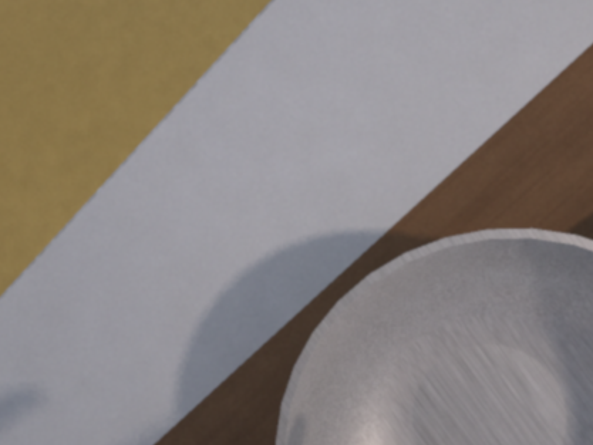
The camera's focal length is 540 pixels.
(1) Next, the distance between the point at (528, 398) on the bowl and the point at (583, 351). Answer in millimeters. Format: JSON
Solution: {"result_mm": 28}
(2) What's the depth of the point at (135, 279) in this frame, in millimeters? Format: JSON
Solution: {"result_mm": 236}
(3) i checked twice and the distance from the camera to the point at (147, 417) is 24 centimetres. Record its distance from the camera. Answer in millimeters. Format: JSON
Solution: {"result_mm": 240}
